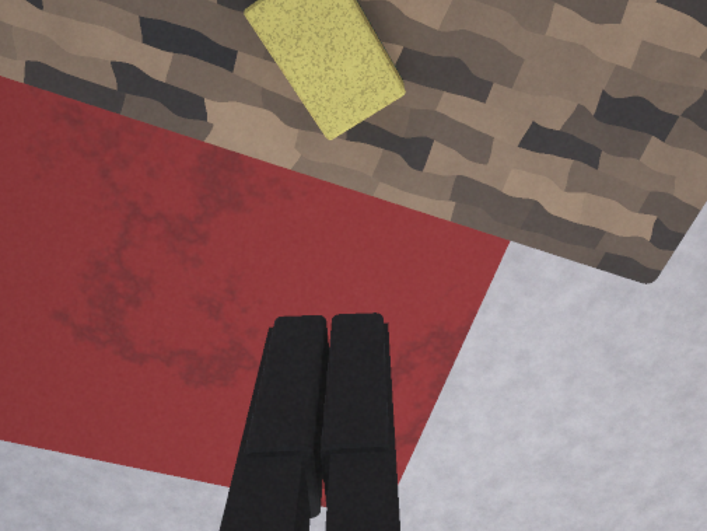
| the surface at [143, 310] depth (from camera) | 472 mm |
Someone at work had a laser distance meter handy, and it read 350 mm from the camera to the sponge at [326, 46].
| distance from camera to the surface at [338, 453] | 89 mm |
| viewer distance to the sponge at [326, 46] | 350 mm |
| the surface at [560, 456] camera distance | 1636 mm |
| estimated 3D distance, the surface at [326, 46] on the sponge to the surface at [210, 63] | 89 mm |
